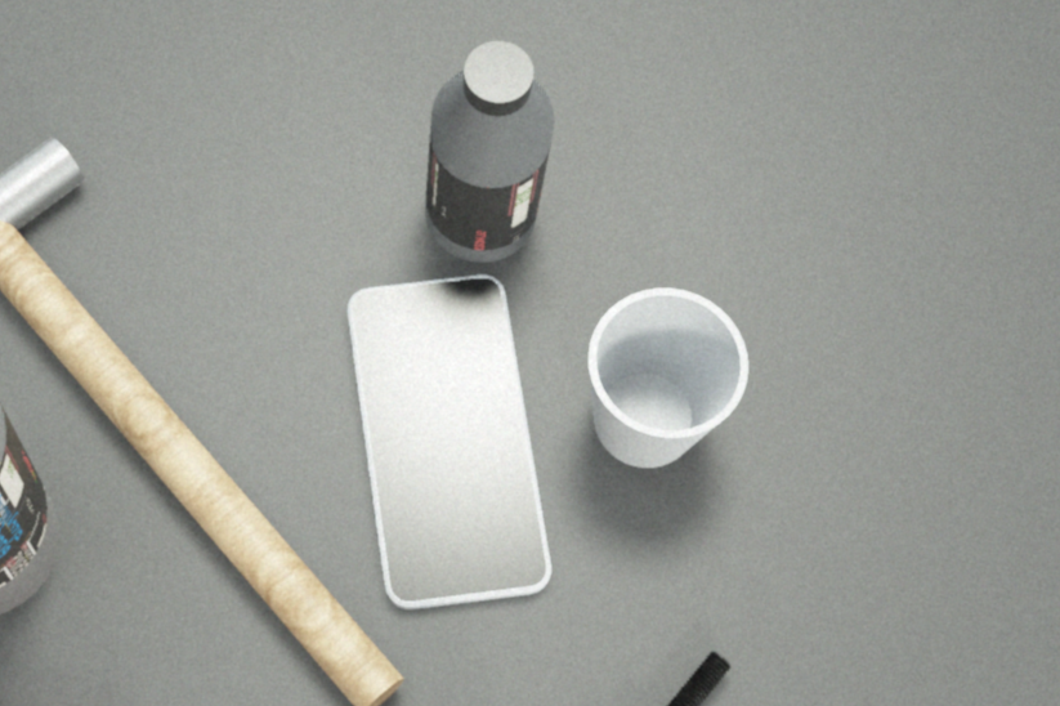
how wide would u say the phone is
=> 7.7 cm
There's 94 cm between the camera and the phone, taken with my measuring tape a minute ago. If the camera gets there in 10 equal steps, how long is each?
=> 9.4 cm
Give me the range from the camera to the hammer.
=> 92.8 cm
